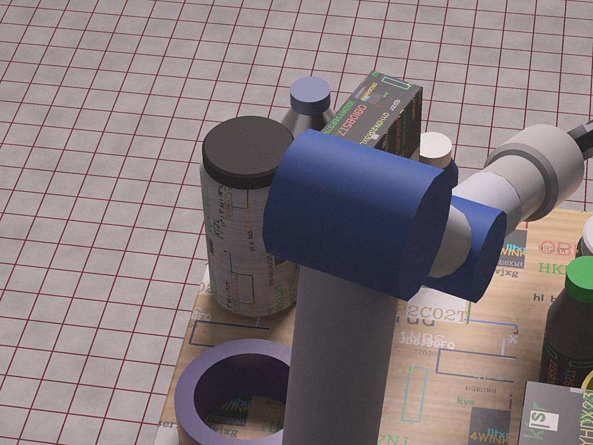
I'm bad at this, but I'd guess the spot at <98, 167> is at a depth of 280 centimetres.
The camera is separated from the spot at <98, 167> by 218.3 centimetres.
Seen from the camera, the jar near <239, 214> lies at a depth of 106.6 centimetres.
